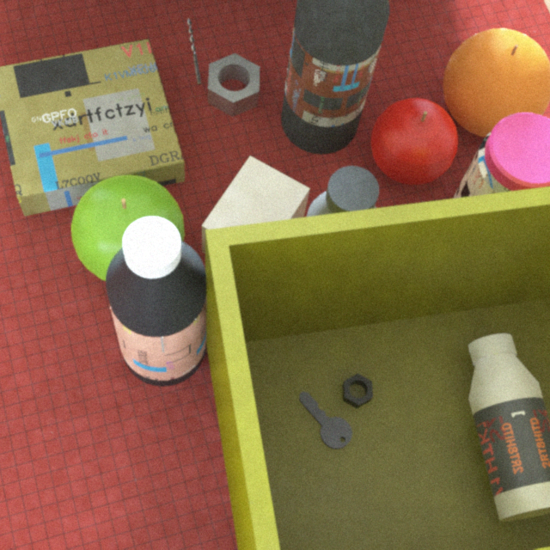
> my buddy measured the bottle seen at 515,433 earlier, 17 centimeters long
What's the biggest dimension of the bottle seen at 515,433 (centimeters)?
17 centimeters
